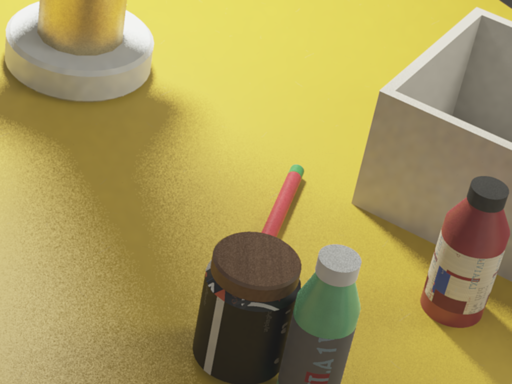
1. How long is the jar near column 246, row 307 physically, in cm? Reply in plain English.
Approximately 11.4cm.
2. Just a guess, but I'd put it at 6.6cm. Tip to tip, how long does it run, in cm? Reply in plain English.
It measures roughly 11.4cm.
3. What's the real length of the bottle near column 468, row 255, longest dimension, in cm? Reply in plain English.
13cm.
